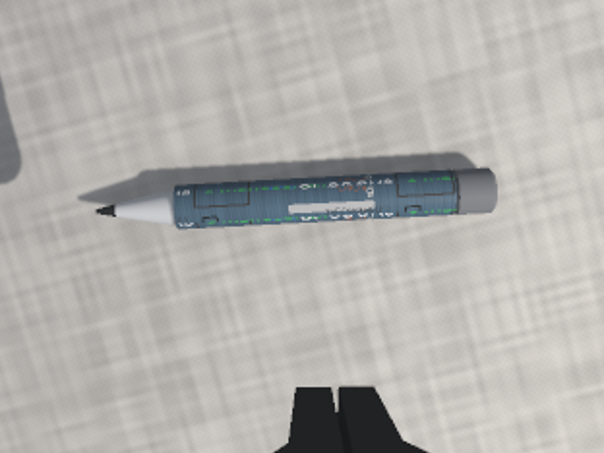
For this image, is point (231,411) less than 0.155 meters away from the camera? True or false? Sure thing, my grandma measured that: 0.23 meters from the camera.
false
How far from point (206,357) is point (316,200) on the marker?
I get 0.061 meters.
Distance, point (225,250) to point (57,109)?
0.065 meters
